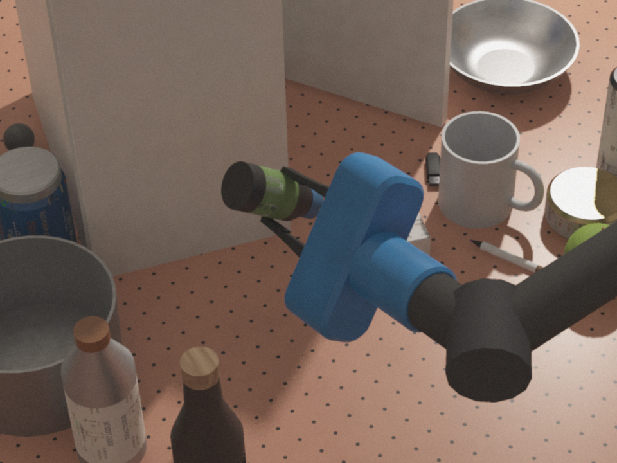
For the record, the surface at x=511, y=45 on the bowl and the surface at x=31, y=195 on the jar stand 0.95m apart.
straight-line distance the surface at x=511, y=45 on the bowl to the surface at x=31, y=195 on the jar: 0.95m
